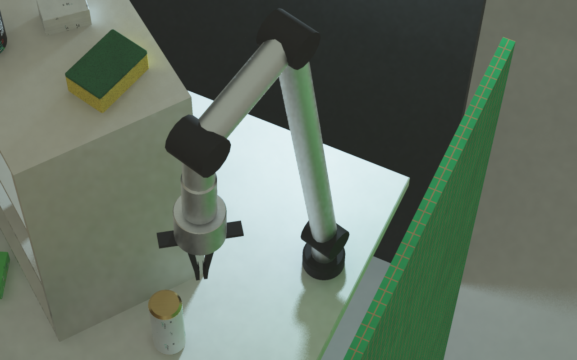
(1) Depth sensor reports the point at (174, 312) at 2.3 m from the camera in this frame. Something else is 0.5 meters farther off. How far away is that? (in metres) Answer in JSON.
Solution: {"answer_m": 2.8}
